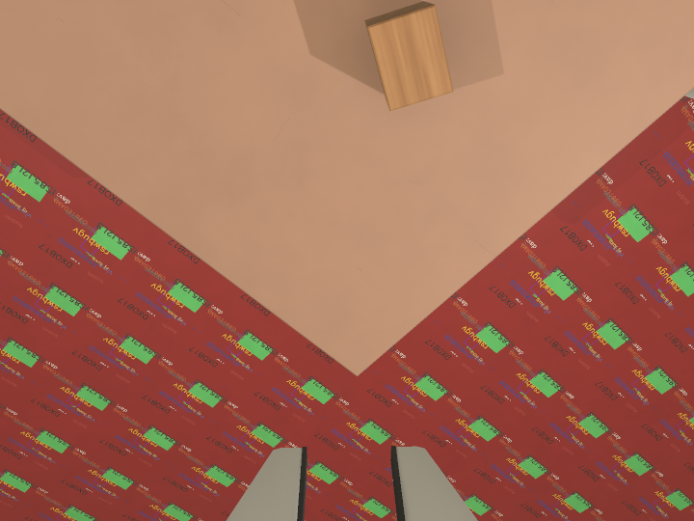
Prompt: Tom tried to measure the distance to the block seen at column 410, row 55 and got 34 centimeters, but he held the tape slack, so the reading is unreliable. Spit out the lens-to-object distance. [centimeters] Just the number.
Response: 36.3

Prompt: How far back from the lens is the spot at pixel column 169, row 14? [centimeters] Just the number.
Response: 40.8

